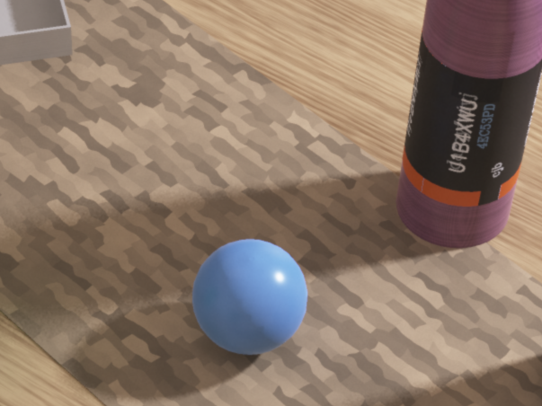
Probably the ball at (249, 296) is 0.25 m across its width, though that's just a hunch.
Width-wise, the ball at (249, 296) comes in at 0.07 m.
